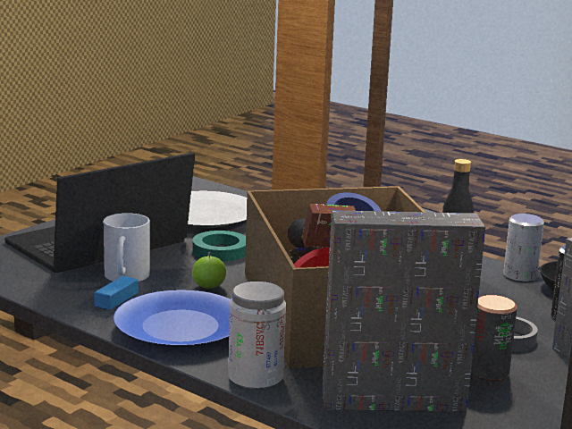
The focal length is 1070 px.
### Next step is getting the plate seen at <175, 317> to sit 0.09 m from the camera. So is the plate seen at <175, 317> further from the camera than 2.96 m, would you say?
No.

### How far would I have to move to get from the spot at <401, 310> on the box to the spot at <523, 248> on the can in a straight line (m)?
Roughly 0.6 m in a straight line.

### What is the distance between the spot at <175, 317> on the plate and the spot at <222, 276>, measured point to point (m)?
Around 0.16 m.

